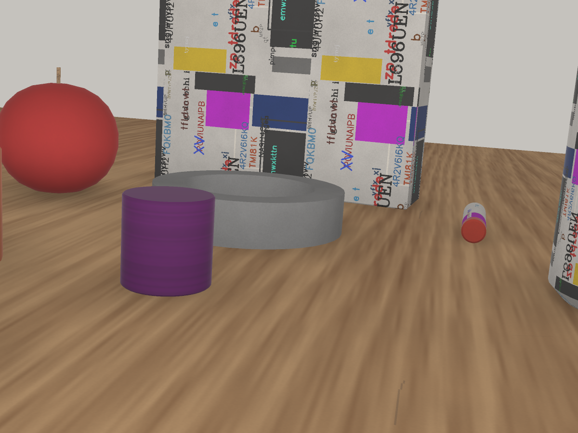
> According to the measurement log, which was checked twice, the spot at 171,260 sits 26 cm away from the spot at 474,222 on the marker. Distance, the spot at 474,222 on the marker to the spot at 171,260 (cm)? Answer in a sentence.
In the real scene, the spot at 474,222 on the marker and the spot at 171,260 are separated by 26 cm, point to point.
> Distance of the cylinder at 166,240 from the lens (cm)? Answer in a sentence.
Measured from the camera, the cylinder at 166,240 is 36.7 cm away.
